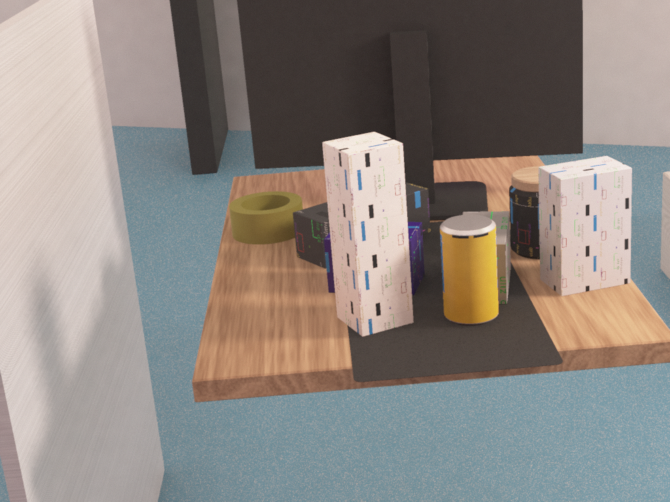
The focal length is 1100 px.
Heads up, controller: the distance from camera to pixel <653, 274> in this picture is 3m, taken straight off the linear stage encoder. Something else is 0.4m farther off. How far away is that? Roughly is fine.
3.4m
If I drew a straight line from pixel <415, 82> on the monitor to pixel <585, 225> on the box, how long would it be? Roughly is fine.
0.4m
